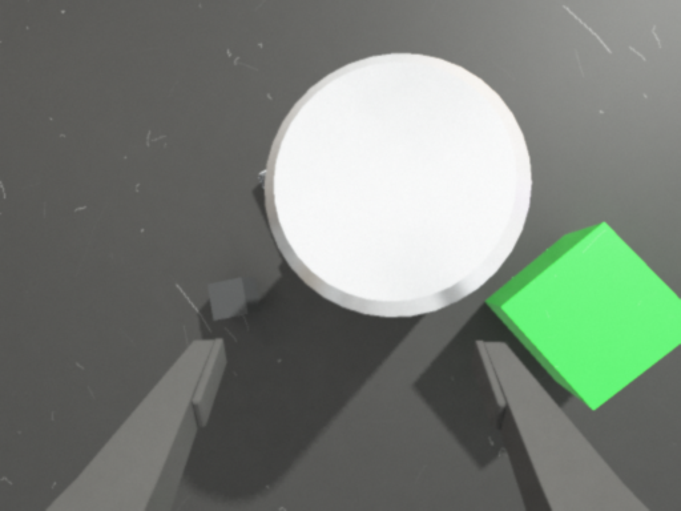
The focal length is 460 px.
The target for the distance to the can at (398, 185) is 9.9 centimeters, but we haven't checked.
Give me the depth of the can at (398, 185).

About 11.1 centimeters

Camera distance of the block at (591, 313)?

About 17 centimeters

